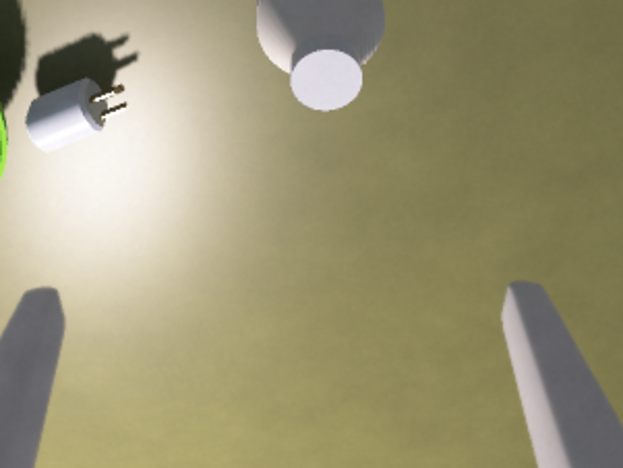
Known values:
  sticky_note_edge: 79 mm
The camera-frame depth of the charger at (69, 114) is 503 mm.
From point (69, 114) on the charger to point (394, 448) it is 467 mm.
